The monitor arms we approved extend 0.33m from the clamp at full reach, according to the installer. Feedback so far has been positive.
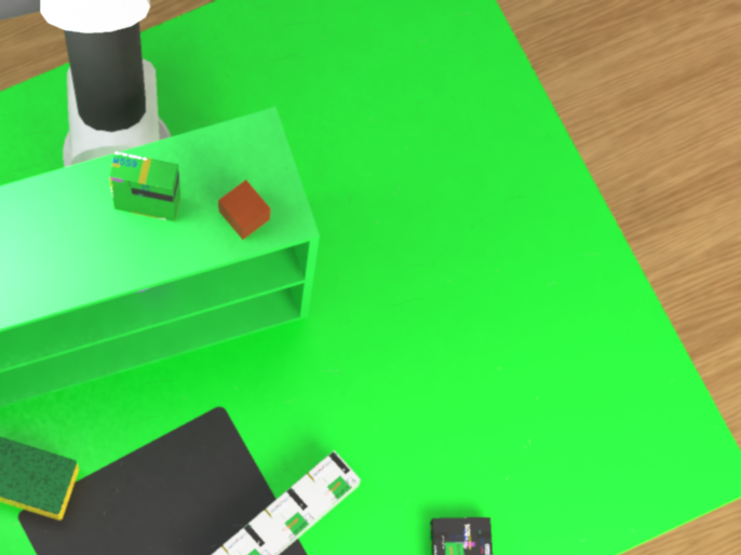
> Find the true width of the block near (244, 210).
For the block near (244, 210), the width is 0.04m.
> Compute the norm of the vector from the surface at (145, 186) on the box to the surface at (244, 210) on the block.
Measured point to point, the surface at (145, 186) on the box and the surface at (244, 210) on the block are 0.12m apart.
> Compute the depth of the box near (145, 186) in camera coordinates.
The camera sees the box near (145, 186) at a depth of 1.98m.
